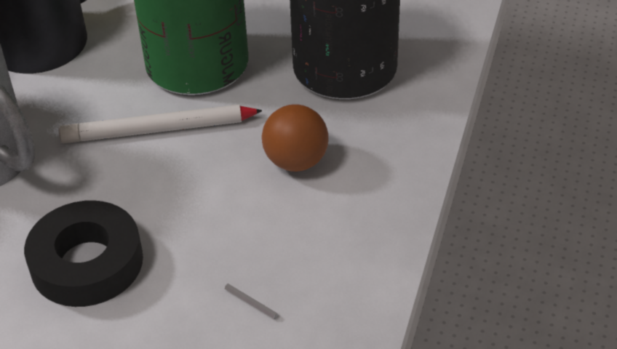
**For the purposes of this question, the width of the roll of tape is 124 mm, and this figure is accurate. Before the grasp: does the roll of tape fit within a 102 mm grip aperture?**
no

